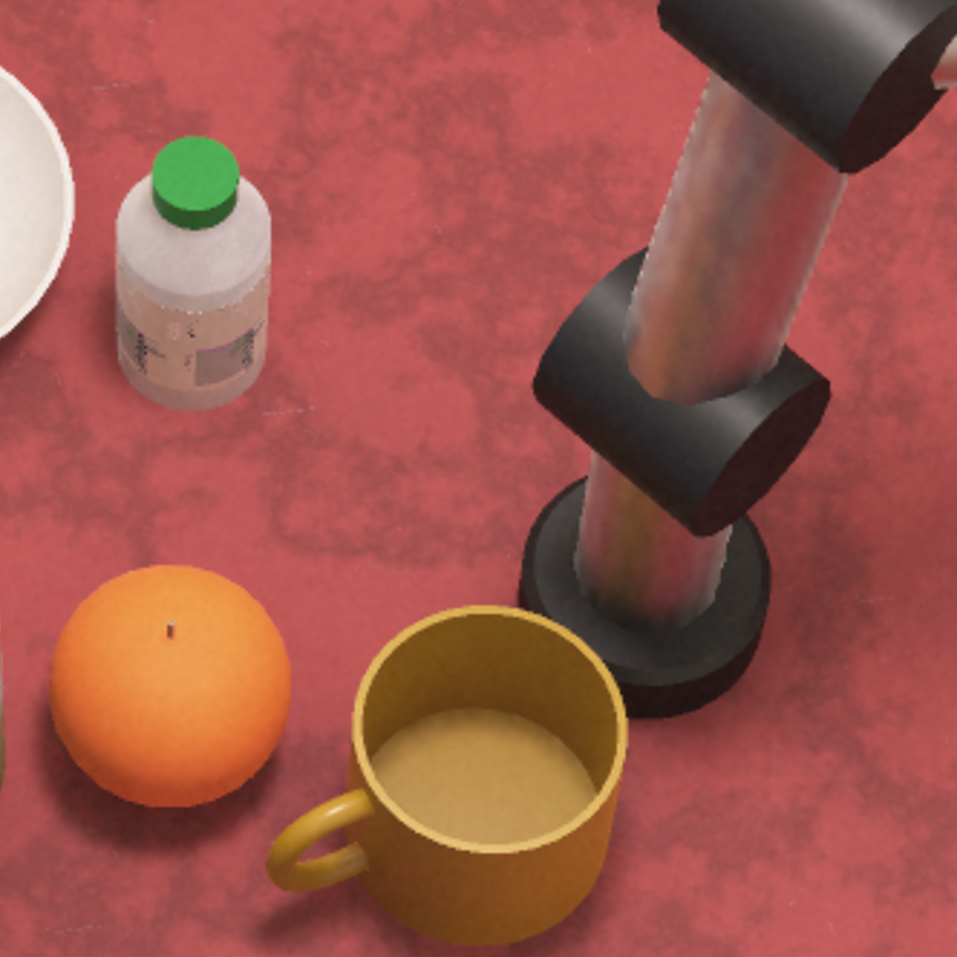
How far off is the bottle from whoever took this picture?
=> 1.8 m
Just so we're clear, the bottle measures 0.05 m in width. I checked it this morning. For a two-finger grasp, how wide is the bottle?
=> 0.05 m
